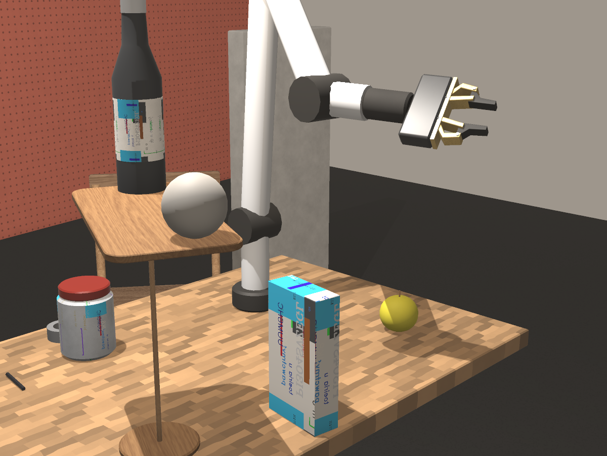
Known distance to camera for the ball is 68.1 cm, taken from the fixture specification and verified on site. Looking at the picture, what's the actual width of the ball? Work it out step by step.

Depth = 68.1 cm (your figure)
Endpoints: (161, 205), (227, 205)
Size in pixels = 227 - 161 = 66 px
Focal length ≈ 870 px
Real size = depth * size in pixels / focal length = 68.1 * 66 / 870 = 5.2 cm
